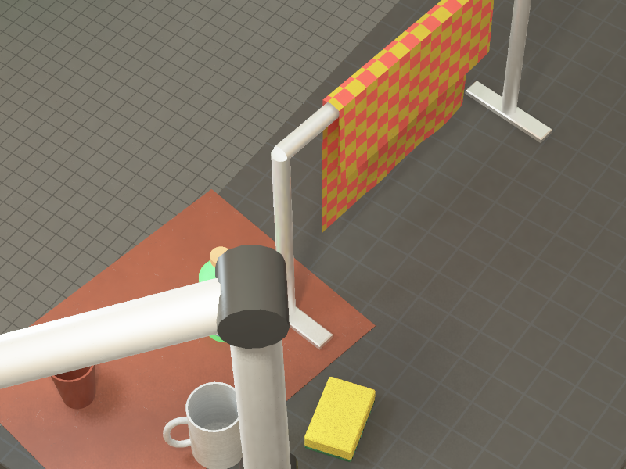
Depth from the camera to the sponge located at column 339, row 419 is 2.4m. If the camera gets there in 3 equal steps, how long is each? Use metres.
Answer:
0.8m.
